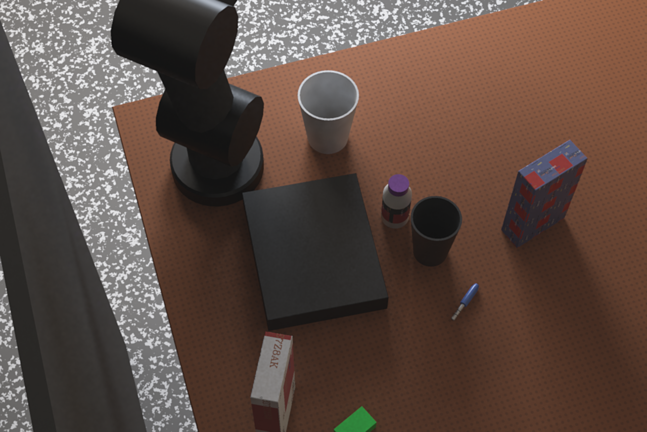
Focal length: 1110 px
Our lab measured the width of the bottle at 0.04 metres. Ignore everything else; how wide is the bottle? 0.04 metres.
